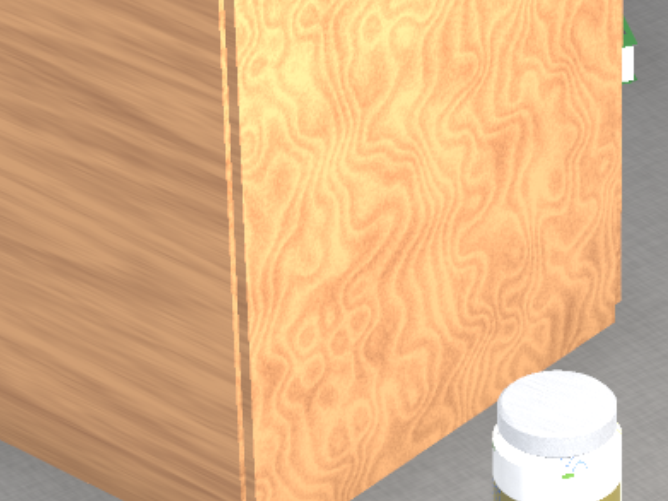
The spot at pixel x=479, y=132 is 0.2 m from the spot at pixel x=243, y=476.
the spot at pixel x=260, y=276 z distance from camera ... 2.2 m
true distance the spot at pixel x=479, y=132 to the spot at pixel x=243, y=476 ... 0.2 m
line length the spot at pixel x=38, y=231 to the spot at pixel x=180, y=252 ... 0.1 m
